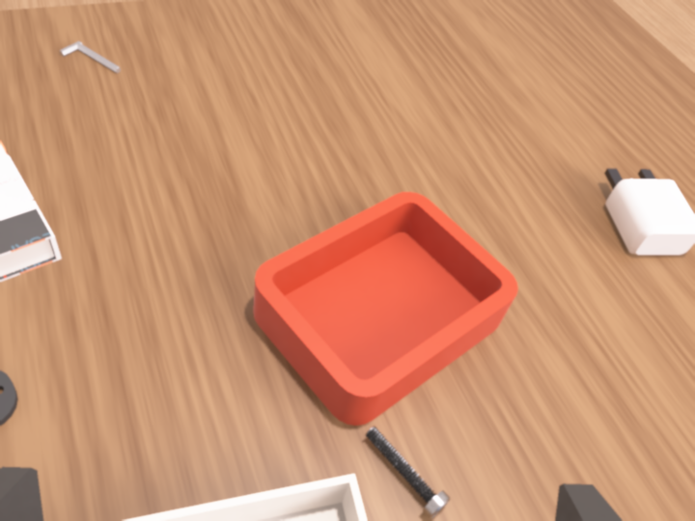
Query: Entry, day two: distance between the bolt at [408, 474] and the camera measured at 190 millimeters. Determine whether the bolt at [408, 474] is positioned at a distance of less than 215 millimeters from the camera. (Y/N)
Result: Y
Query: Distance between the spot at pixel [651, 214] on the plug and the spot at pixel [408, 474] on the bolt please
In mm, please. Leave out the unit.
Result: 148
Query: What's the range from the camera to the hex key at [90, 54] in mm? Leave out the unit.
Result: 300
